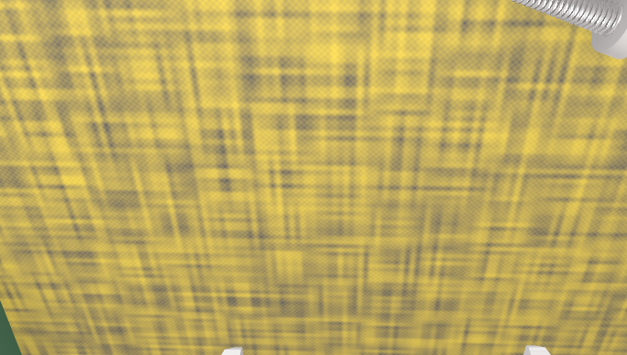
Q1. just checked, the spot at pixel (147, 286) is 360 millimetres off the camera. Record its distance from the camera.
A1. 360 millimetres

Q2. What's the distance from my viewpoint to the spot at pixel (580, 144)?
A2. 284 millimetres

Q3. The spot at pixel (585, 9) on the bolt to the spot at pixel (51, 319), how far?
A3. 350 millimetres

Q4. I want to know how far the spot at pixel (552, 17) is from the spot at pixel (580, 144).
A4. 69 millimetres

